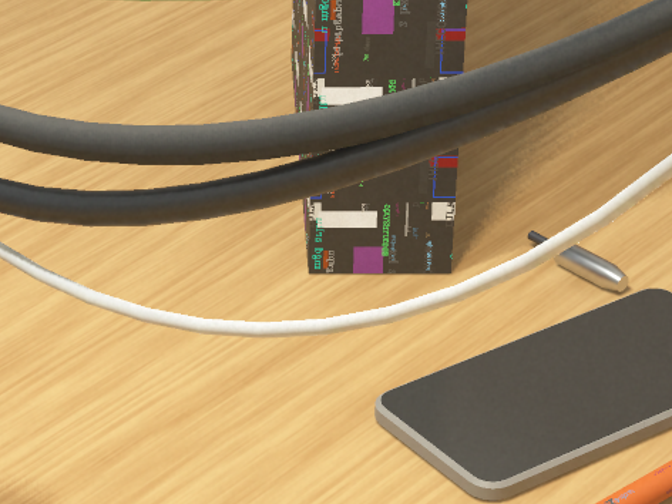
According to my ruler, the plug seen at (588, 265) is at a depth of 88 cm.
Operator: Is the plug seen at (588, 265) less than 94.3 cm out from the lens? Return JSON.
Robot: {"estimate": true}
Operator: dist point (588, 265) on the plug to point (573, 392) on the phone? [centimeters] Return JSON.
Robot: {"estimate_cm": 8}
